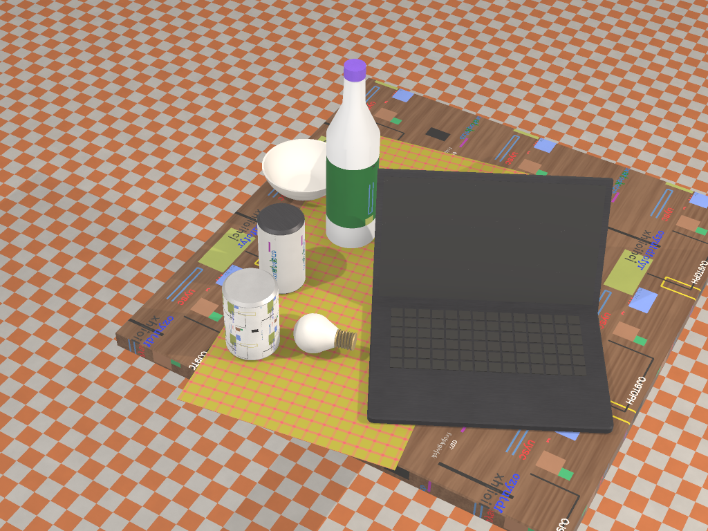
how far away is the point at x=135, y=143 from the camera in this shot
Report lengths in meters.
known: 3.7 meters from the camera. 3.7 meters
